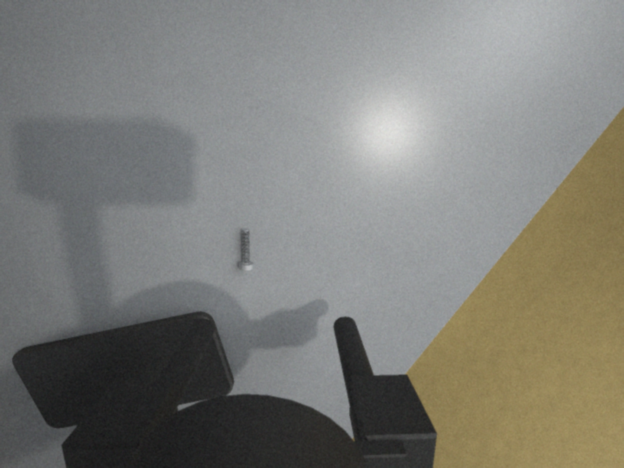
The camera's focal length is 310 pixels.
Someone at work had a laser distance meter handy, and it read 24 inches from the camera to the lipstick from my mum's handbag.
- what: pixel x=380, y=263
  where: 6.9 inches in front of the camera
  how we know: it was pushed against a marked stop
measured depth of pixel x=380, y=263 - 6.9 inches
